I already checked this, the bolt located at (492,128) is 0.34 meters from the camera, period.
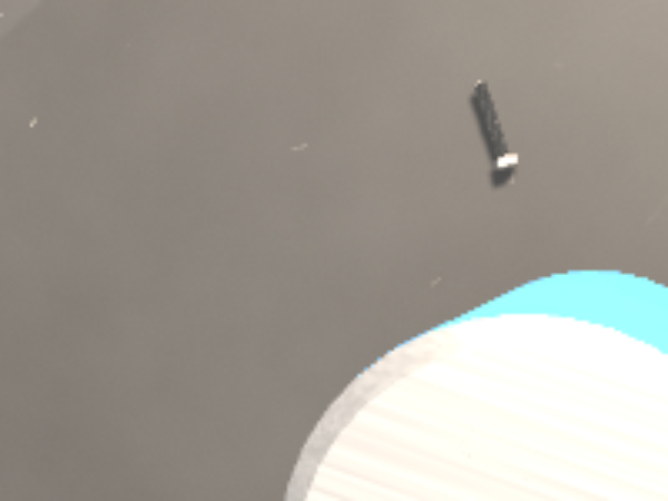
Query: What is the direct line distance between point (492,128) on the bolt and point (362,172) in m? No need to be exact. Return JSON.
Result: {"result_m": 0.04}
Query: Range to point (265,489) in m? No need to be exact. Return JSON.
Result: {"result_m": 0.37}
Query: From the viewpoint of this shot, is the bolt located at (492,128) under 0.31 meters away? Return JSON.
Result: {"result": false}
